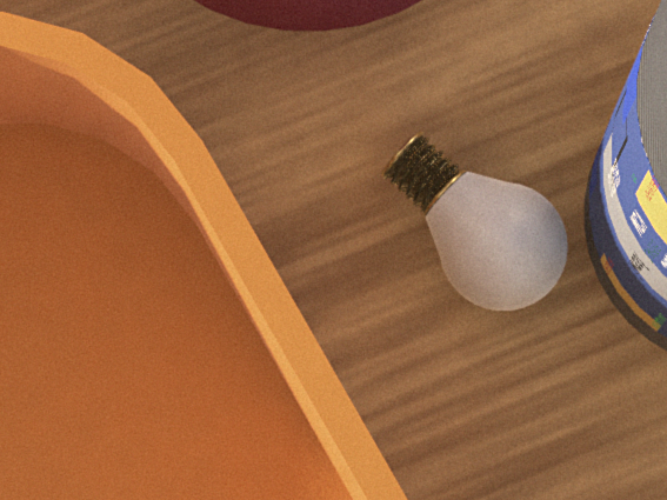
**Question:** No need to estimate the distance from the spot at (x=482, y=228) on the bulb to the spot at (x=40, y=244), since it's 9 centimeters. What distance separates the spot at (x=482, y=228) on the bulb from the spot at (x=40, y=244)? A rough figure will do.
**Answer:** 9 centimeters

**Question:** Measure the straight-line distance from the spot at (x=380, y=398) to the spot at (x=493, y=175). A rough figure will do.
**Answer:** 5 centimeters

